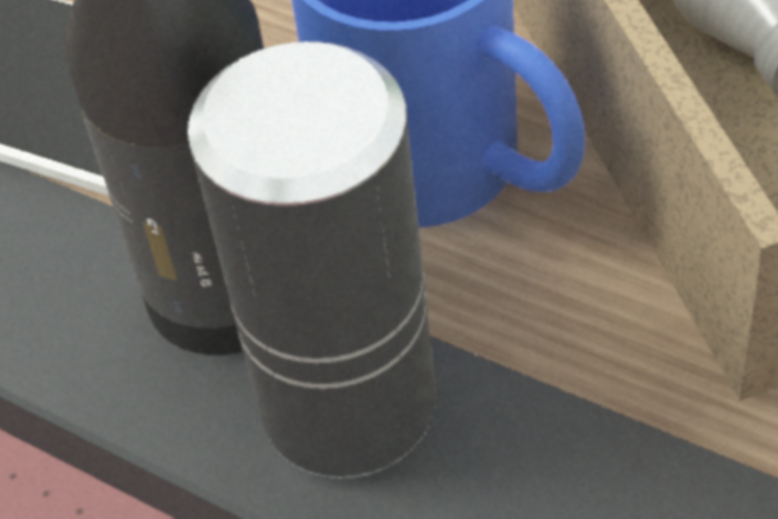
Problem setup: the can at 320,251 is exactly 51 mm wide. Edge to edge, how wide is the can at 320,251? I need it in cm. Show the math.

Actual size ≈ 5.1 cm, as given
There's nothing to calculate: the width is 5.1 cm.
